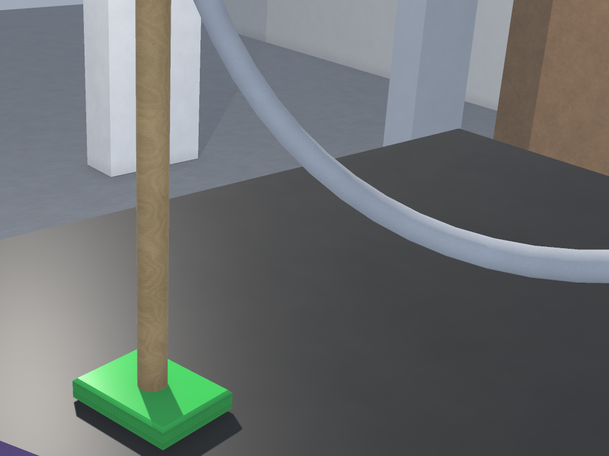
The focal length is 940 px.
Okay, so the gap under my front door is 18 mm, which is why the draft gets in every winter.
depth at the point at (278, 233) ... 802 mm
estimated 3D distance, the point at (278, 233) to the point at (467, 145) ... 359 mm
